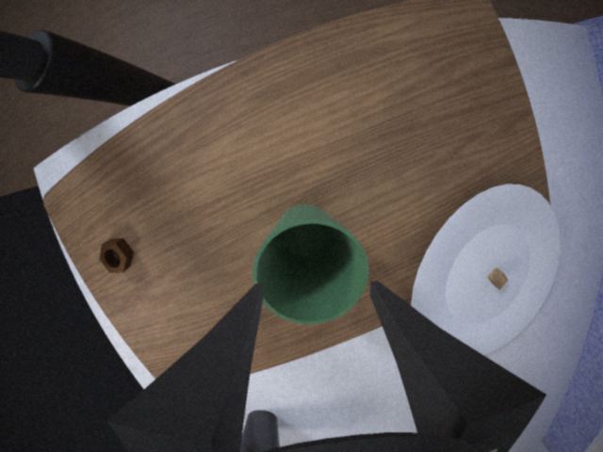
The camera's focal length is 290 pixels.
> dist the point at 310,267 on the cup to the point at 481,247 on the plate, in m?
roughly 0.229 metres
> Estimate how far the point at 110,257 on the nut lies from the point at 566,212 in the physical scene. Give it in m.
roughly 0.664 metres
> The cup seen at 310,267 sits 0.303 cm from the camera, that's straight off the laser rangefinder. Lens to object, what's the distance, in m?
I think there's been a mix-up: it looks like 0.303 metres, not 0.303 cm.
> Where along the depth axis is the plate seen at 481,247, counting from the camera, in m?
roughly 0.333 metres
